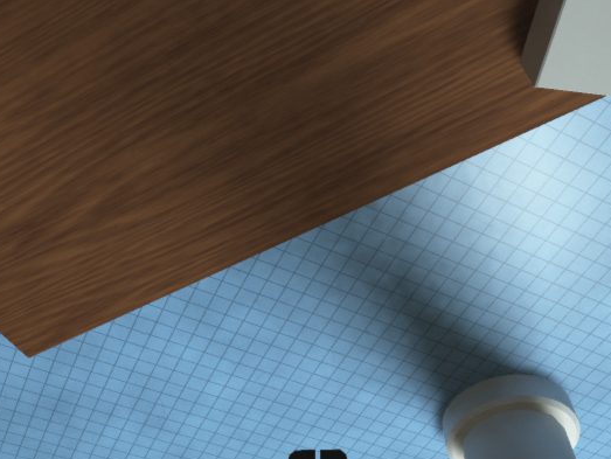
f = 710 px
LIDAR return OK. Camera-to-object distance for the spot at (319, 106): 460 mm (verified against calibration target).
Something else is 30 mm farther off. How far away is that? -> 490 mm
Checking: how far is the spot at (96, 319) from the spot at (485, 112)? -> 335 mm
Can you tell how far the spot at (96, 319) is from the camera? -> 566 mm
